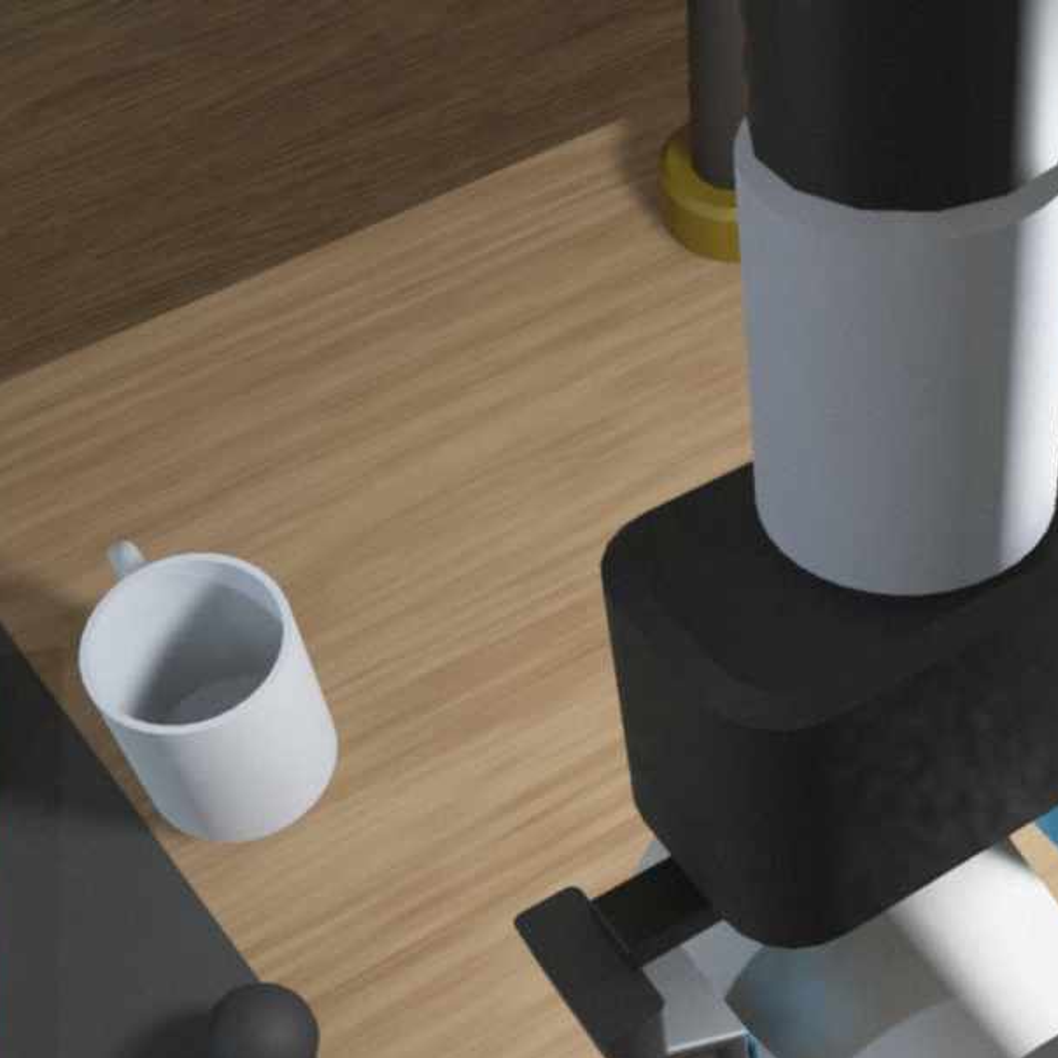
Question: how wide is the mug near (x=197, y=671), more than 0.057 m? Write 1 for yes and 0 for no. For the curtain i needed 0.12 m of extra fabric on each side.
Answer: 1

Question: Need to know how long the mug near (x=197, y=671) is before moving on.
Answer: 0.109 m

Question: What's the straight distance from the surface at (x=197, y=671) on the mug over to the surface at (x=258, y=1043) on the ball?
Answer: 0.163 m

